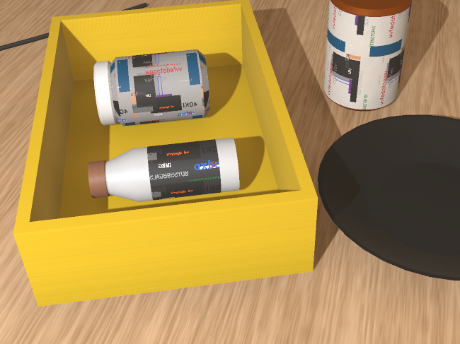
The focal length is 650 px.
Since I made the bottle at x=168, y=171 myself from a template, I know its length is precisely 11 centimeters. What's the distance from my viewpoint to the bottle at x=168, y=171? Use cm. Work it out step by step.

True size = 11.0 cm (from the question)
Edges: (88, 180), (237, 163)
Apparent size = √((237 − 88)² + (180 − 163)²) = 150 px
Depth = focal length × true size / apparent size = 650 × 11.0 / 150 = 47.7 cm
